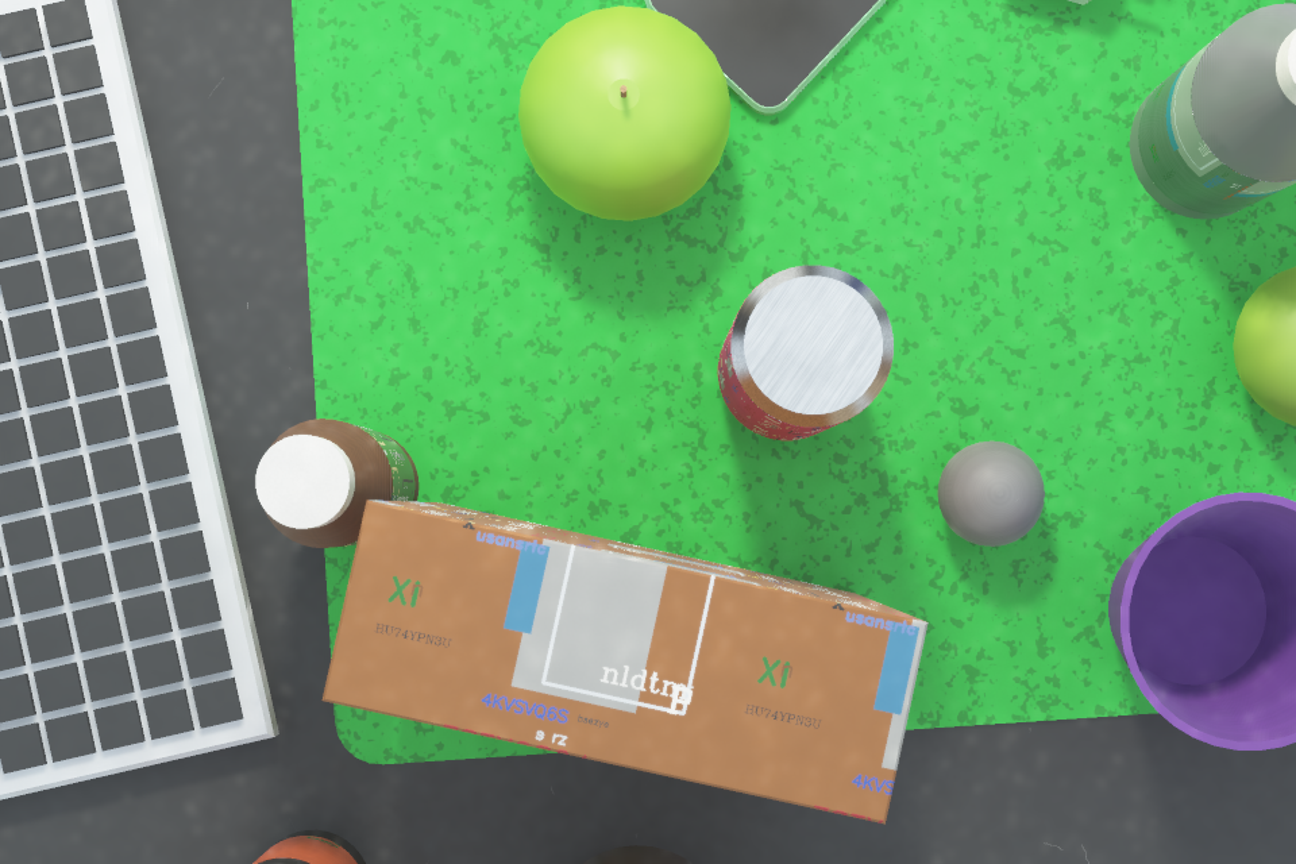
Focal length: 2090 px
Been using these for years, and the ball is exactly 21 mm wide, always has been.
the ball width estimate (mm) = 21
